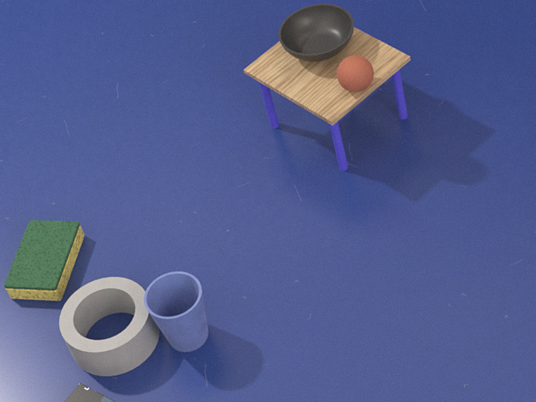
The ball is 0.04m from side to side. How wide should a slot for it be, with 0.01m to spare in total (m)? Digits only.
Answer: 0.05
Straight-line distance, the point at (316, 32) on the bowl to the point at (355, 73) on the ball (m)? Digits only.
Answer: 0.12
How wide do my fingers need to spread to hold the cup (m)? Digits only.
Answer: 0.06
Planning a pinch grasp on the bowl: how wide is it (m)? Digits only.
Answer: 0.09
